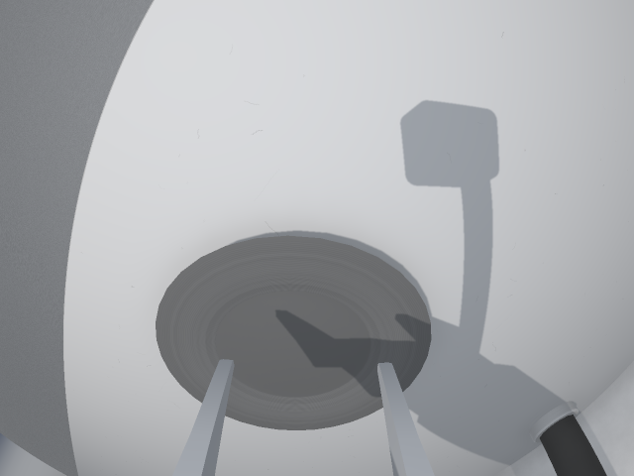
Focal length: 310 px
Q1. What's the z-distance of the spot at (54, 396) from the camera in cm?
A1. About 126.9 cm.

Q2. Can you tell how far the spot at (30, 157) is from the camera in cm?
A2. About 69.4 cm.

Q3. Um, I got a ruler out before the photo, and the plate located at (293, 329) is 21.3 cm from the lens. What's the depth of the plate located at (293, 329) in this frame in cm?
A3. 21.3 cm.

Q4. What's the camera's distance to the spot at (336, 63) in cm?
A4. About 14.3 cm.

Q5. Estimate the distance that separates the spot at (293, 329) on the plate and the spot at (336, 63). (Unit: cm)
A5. About 17 cm.

